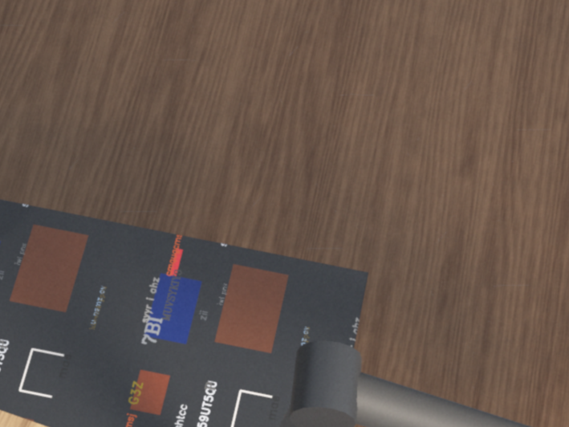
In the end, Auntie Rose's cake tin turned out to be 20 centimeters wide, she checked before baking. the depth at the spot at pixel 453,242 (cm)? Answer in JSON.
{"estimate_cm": 338}
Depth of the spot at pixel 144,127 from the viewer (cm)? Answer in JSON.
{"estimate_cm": 348}
